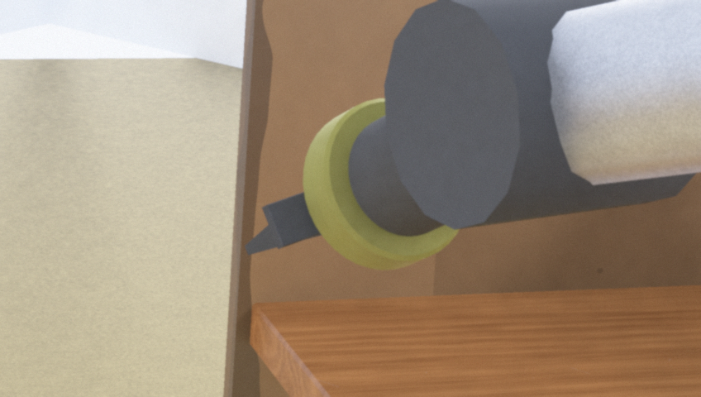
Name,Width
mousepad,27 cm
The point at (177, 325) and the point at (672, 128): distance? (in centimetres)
291.1
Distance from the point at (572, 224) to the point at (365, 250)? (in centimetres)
45.8
